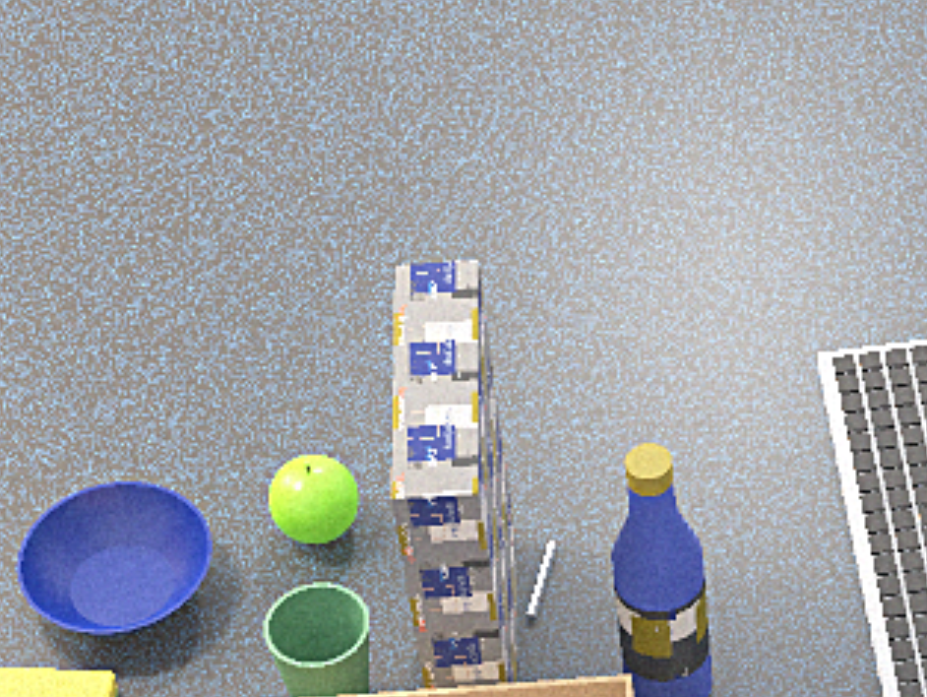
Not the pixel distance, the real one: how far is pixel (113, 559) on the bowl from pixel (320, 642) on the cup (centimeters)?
Roughly 19 centimeters
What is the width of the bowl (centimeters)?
Roughly 13 centimeters
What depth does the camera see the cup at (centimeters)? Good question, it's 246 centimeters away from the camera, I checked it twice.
246 centimeters
